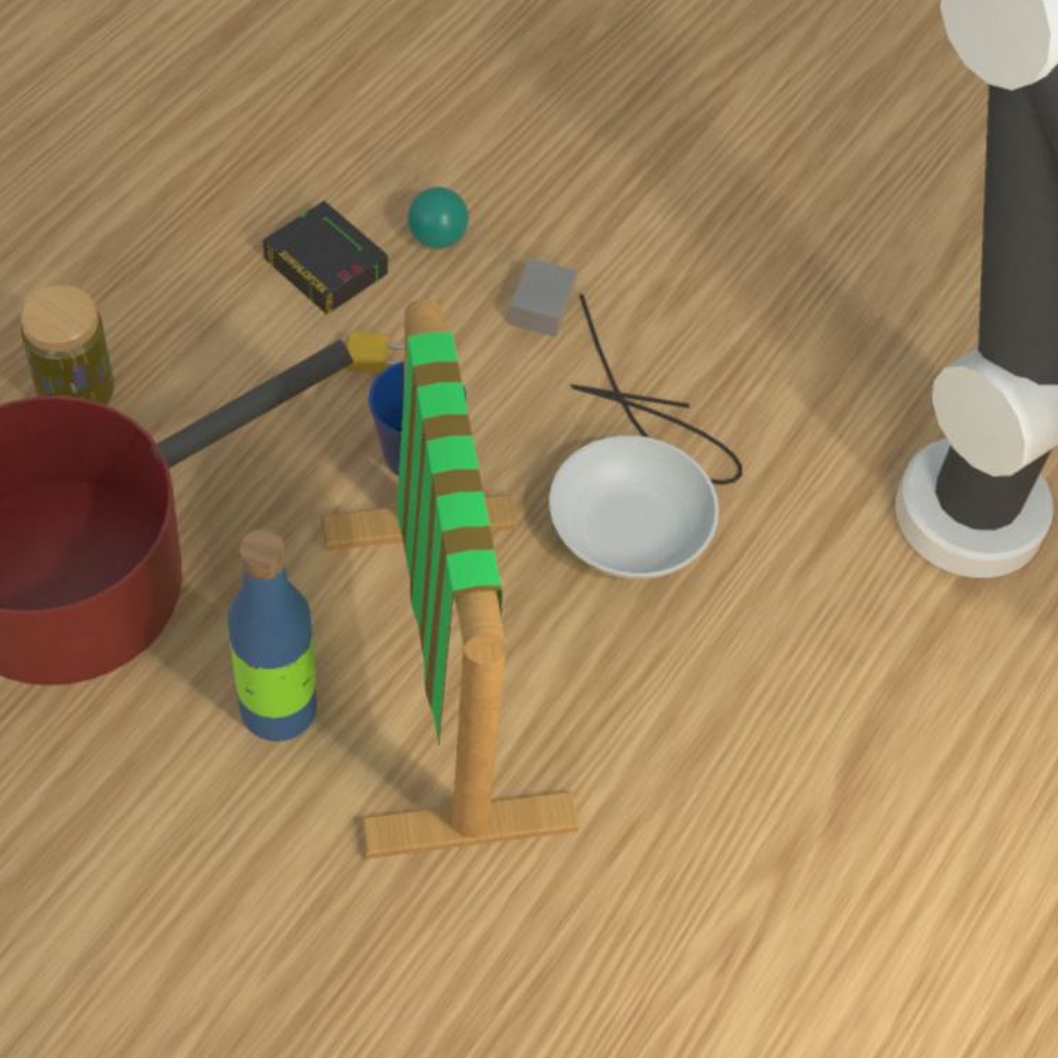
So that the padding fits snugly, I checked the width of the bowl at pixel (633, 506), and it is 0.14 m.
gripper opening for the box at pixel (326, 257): 0.1 m.
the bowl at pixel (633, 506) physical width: 0.14 m.
